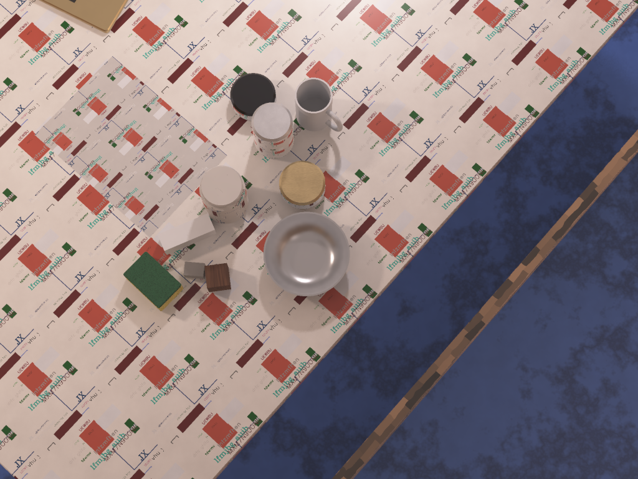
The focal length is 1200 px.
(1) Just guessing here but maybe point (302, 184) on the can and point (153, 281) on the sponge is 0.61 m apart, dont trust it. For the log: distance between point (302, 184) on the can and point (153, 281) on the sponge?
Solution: About 0.32 m.
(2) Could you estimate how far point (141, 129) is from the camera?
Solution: About 2.25 m.
